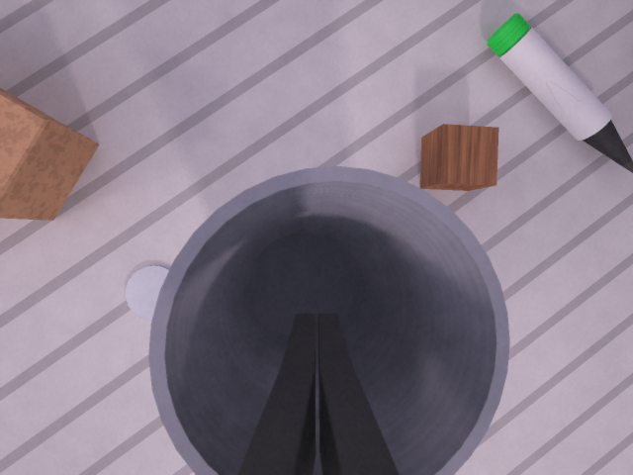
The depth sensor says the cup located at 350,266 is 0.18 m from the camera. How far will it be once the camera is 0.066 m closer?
0.114 m
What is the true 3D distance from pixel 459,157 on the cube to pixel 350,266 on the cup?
about 0.064 m
